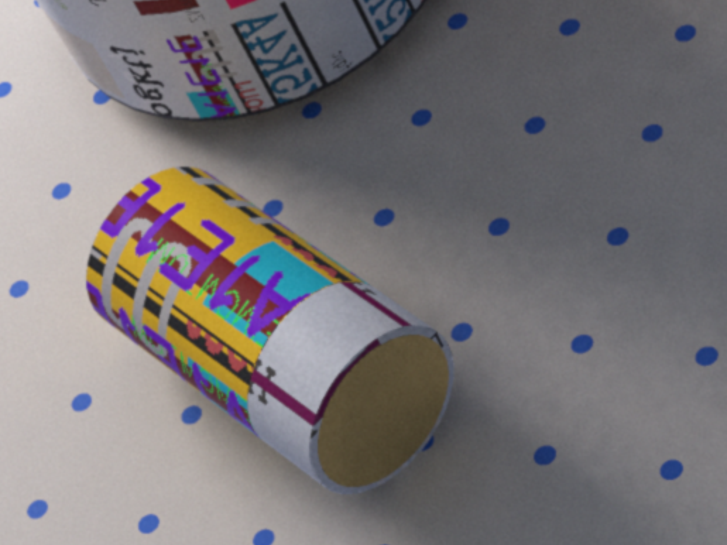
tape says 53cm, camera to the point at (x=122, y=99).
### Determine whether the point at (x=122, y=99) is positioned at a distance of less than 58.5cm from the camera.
yes

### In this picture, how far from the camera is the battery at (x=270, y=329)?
46.6cm

